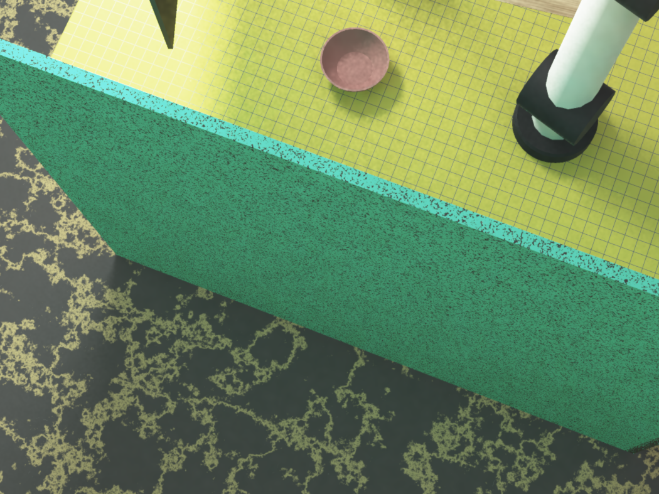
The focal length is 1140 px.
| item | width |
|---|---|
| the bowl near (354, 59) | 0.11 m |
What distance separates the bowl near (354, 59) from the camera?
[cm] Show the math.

Physical size = 11.0 cm (from the question)
Opposite edges: (331, 35), (378, 82)
Size in the image = sqrt((378 - 331)**2 + (82 - 35)**2) = 66 px
Distance from the camera = focal length * physical size / size in the image = 1140 * 11.0 / 66 = 190.0 cm
